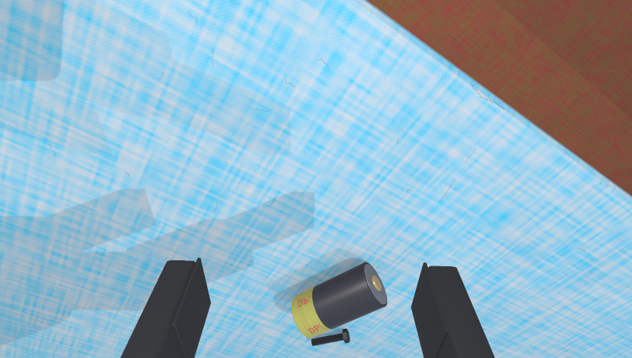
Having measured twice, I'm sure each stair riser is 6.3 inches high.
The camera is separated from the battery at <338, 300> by 7.5 inches.
